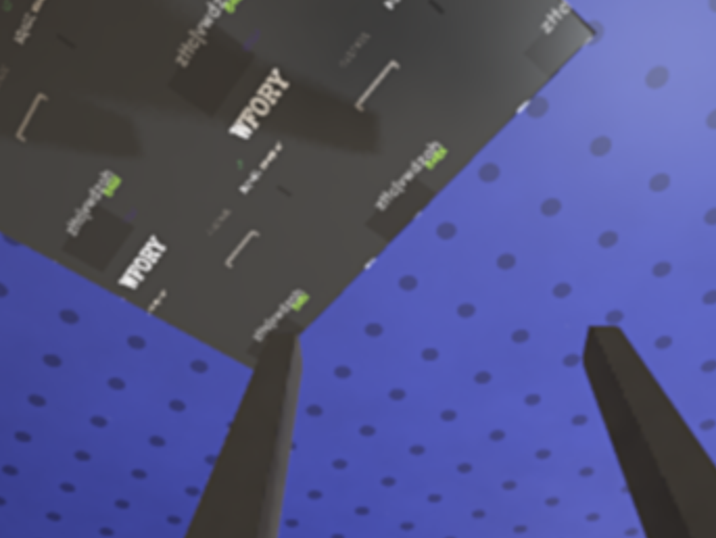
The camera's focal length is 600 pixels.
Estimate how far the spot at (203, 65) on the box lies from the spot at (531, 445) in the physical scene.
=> ~292 mm
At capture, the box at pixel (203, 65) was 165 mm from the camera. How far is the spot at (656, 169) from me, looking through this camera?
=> ~259 mm
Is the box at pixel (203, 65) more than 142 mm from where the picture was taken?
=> Yes
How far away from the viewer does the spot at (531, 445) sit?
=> ~363 mm
